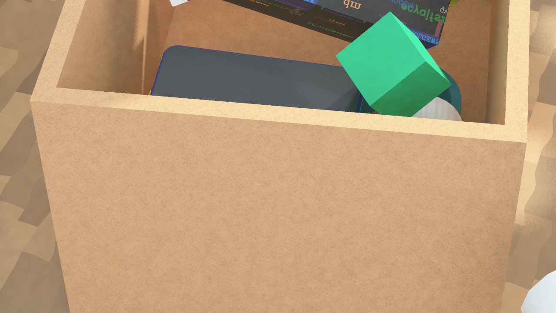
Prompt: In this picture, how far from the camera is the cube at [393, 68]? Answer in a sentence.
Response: The depth is 37.2 inches.

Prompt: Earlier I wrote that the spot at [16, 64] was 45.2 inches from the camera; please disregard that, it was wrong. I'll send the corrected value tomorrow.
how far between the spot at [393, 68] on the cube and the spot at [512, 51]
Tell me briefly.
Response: Looks like 3.1 inches.

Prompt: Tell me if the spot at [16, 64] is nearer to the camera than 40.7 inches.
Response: No

